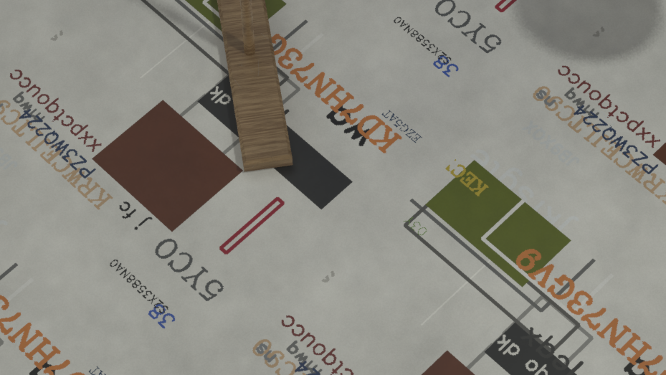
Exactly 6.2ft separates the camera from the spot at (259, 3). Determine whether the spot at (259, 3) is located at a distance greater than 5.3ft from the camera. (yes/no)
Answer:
yes
